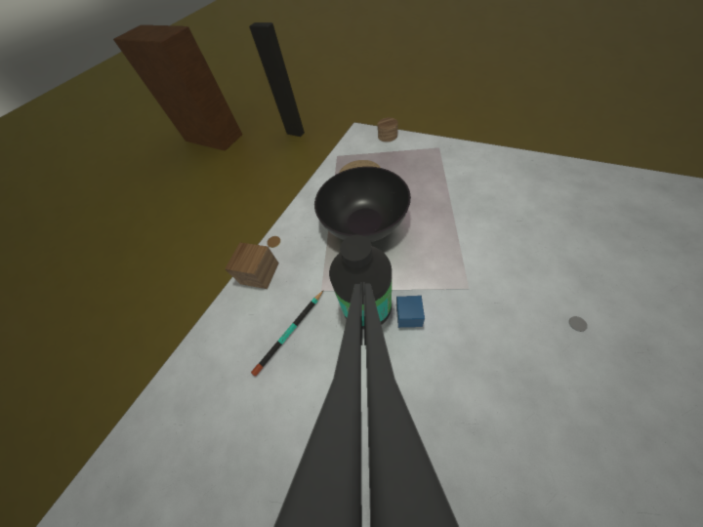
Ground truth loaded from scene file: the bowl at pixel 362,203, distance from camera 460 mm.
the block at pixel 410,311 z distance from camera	321 mm
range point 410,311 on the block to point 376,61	2749 mm
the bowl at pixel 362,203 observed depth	460 mm
